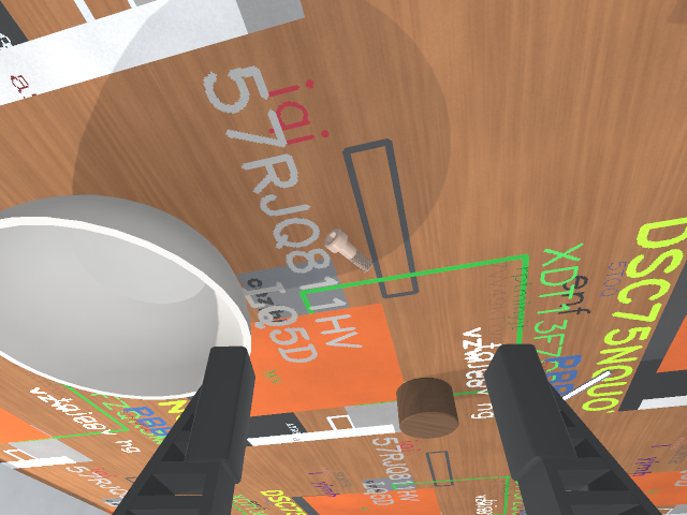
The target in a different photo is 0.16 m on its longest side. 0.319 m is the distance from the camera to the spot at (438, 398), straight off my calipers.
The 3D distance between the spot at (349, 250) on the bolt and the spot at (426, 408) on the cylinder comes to 0.16 m.
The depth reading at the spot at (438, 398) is 0.319 m.
